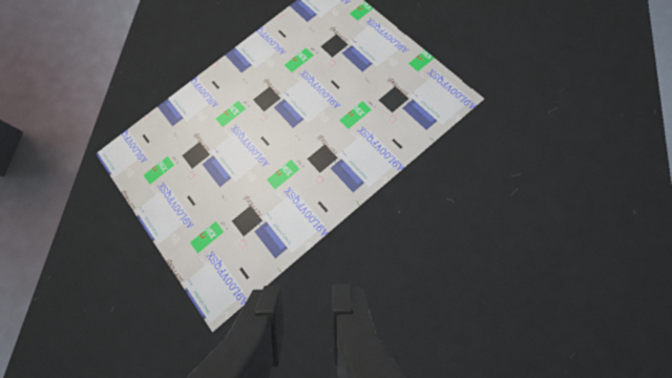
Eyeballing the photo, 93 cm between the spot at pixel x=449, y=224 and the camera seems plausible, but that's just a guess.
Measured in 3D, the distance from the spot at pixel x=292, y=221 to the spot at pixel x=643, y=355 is 27 cm.
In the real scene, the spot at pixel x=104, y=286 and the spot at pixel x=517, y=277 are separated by 33 cm, point to point.
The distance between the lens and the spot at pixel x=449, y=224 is 32 cm.
